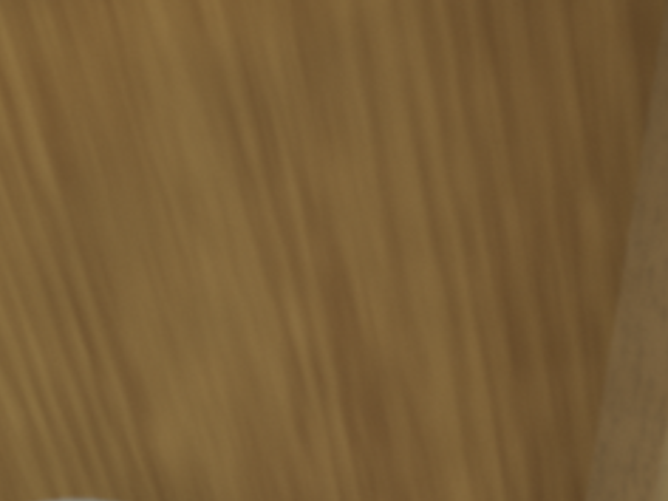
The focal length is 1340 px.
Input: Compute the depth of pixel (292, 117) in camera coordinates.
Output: 22 centimetres.
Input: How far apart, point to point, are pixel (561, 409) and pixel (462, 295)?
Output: 2.9 centimetres.
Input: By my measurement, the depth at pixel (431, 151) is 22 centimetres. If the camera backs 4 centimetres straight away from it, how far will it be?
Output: 26 centimetres.
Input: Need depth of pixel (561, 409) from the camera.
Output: 23.9 centimetres.
